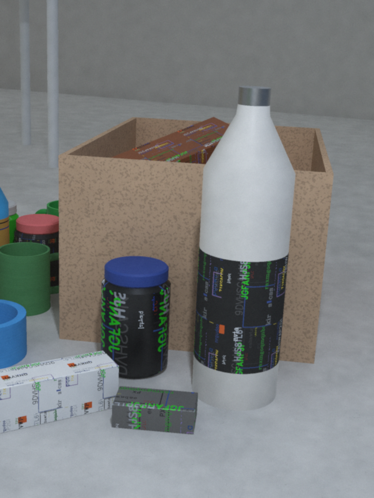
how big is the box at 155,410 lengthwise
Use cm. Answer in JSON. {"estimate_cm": 7.8}
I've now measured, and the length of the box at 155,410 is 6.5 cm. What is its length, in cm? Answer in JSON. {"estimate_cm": 6.5}
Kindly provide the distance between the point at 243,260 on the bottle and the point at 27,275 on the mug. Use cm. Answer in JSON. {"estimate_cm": 28.9}
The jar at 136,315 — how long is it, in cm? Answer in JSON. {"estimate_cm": 10.9}
